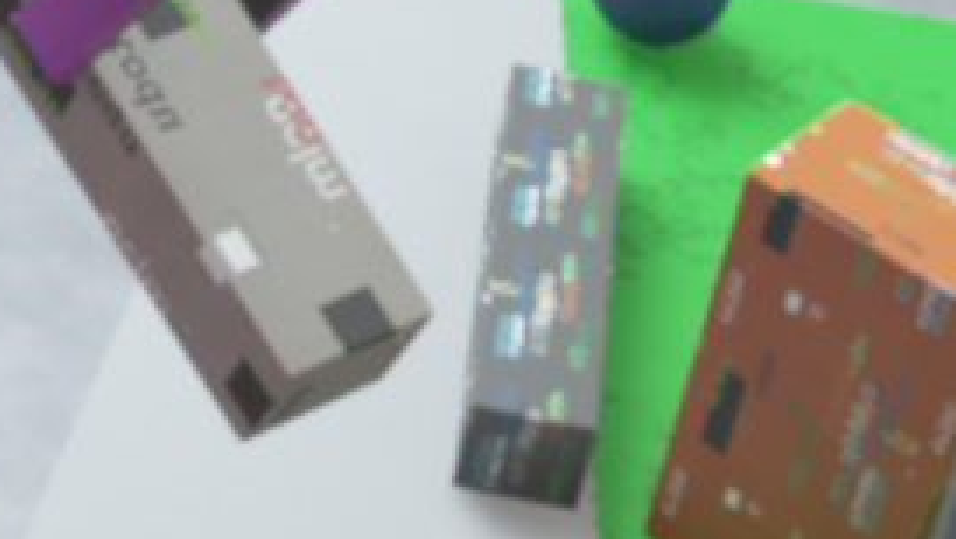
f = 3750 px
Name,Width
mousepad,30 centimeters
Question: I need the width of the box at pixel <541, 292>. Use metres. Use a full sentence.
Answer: The box at pixel <541, 292> has a width of 0.04m.

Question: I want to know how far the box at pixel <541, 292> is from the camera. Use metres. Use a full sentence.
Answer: The distance from the camera to the box at pixel <541, 292> is 1.26m.

